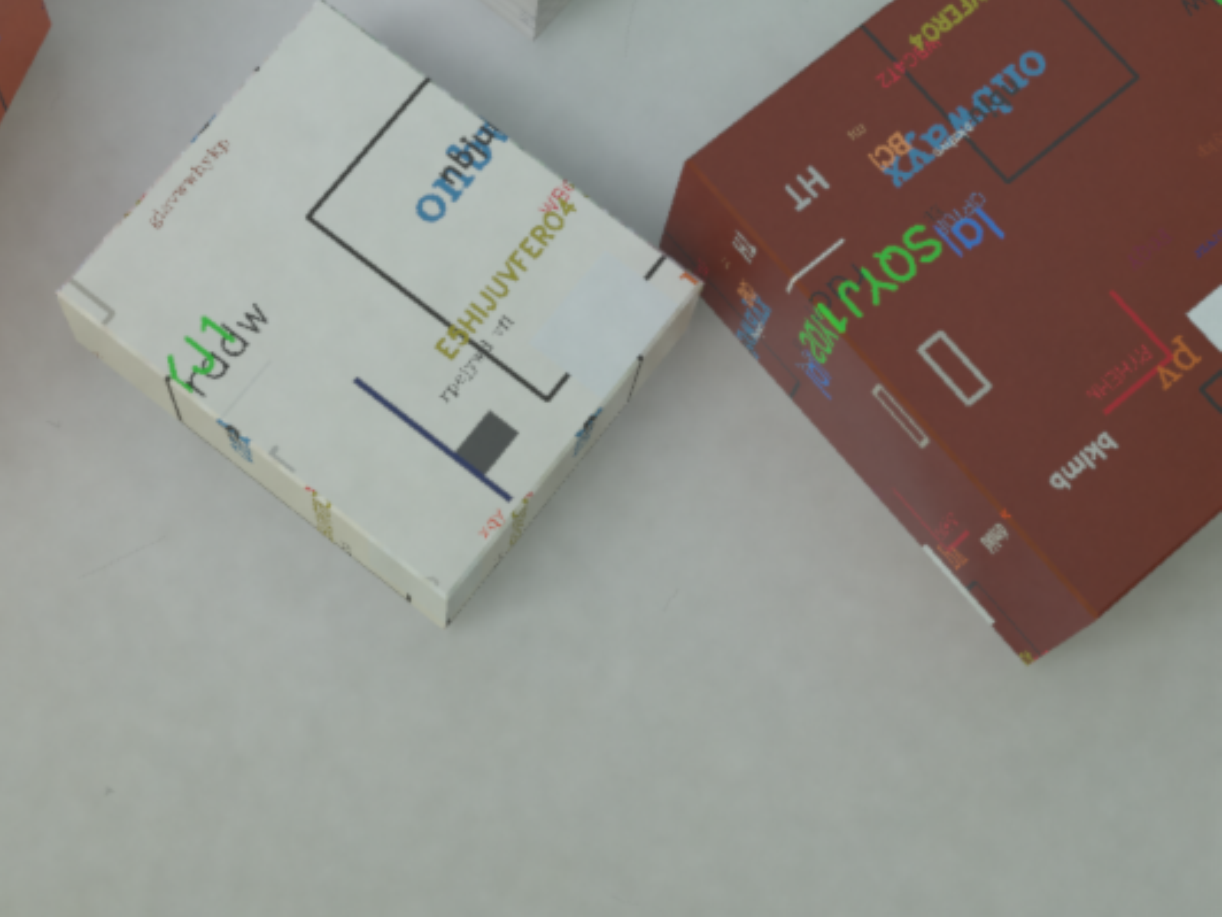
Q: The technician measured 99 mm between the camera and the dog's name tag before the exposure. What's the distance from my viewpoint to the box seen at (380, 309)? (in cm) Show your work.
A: Actual size ≈ 9.0 cm
Endpoints: (184, 149), (579, 460)
Apparent size = √((579 - 184)² + (460 - 149)²) = 503 px
Focal length ≈ 2360 px
Depth = focal length × actual size / apparent size = 2360 × 9.0 / 503 = 42.2 cm
